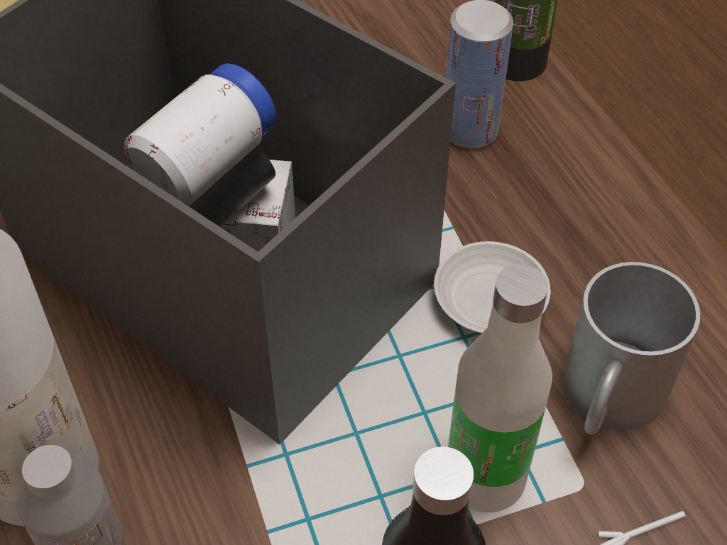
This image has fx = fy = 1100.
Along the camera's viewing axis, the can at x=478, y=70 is 94 centimetres out.
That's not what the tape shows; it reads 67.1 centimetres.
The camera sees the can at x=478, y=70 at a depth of 67.1 centimetres.
